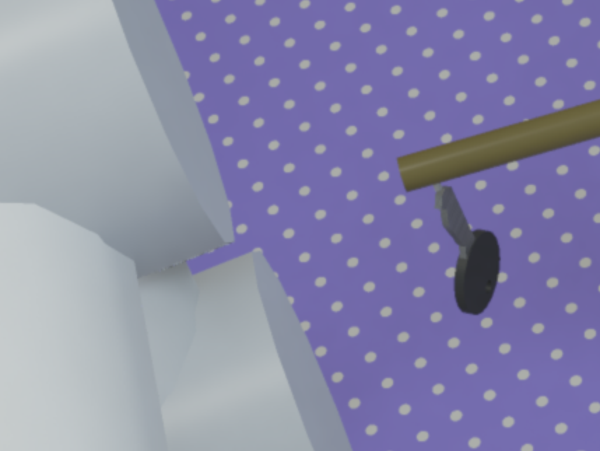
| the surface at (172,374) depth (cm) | 76.4 |
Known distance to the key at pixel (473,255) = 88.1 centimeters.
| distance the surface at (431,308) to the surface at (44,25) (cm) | 37 |
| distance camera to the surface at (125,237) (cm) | 72.5 |
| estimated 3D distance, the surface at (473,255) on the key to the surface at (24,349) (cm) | 21.7 |
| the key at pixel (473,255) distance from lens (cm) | 88.1 |
